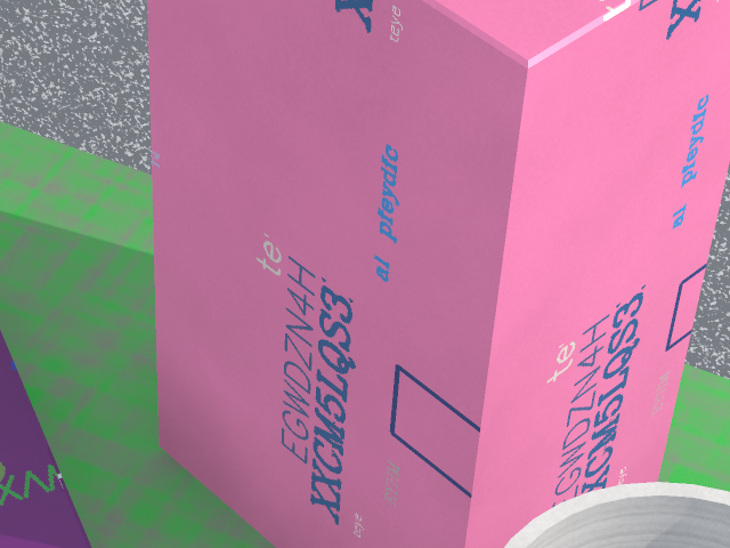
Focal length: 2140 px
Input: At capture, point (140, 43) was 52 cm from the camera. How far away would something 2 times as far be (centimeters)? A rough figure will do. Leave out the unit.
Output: 104
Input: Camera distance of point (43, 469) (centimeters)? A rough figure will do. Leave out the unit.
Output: 34
